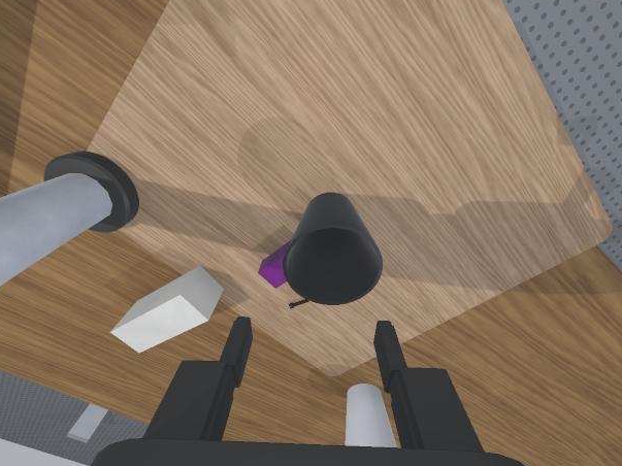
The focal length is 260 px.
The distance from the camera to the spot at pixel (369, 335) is 39.9 cm.
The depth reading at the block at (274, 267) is 31 cm.
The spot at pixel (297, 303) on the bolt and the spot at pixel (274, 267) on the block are 8.4 cm apart.
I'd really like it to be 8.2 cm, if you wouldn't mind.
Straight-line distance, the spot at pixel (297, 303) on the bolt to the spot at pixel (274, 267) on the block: 8.4 cm.
